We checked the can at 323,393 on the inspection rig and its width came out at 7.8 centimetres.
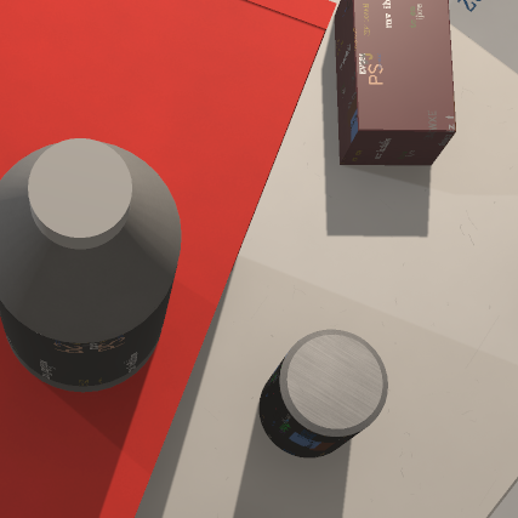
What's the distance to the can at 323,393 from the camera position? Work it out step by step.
Physical size = 7.8 cm, as given
Edge pixels: (285, 357), (359, 432)
Size in the image = √((359 - 285)² + (432 - 357)²) = 105 px
Focal length ≈ 1450 px
Depth = focal length · physical size / size in the image = 1450 · 7.8 / 105 = 107.7 cm
